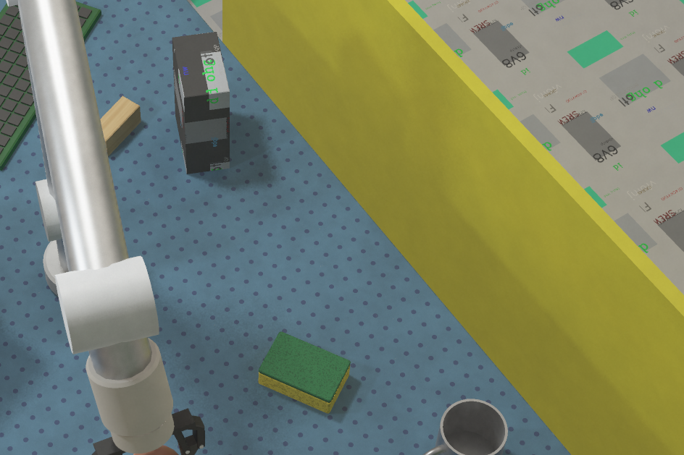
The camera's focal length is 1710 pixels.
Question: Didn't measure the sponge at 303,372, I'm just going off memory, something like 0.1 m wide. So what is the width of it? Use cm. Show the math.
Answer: Depth ≈ 207.0 cm
Edges: (292, 398), (315, 345)
Span in the image = √((315 - 292)² + (398 - 345)²) = 58 px
Real span = depth · span in the image / focal length = 207.0 · 58 / 1710 = 7.0 cm
